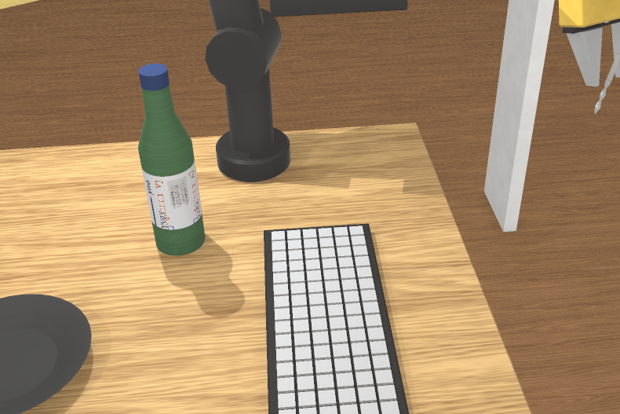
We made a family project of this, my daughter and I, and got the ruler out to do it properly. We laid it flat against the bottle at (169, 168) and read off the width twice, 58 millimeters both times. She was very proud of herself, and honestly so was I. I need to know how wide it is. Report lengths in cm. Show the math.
Physical size = 5.8 cm, as given
No estimate is needed, so the answer is 5.8 cm.
